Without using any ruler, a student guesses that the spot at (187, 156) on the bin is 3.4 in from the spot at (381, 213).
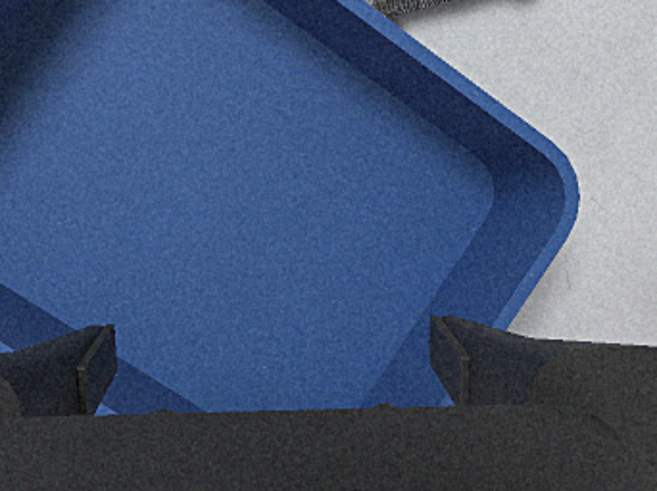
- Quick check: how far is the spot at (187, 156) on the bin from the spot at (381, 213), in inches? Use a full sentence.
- The straight-line distance between the spot at (187, 156) on the bin and the spot at (381, 213) is 4.2 in.
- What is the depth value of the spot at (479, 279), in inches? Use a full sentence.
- In camera coordinates, the spot at (479, 279) has a depth of 13.5 in.
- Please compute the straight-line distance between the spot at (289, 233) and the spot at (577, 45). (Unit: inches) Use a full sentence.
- The spot at (289, 233) and the spot at (577, 45) are 7.5 in apart.
